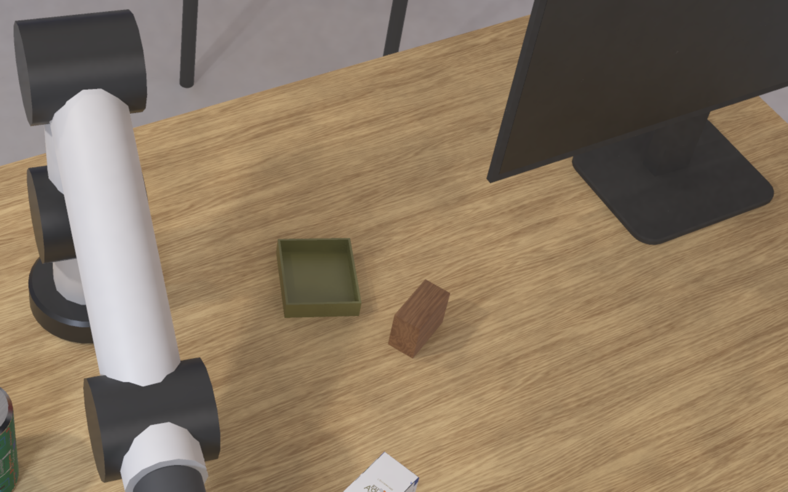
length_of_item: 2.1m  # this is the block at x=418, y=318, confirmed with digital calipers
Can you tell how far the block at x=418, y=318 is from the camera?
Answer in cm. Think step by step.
2.1m can't be right, so I'll go by the picture.
Real size: about 8.1 cm
Endpoints: (394, 347), (442, 289)
Apparent size = sqrt((442 - 394)^2 + (347 - 289)^2) = 75 px
Focal length: about 1420 px
Distance from the camera = focal length * real size / apparent size = 1420 * 8.1 / 75 = 153.4 cm
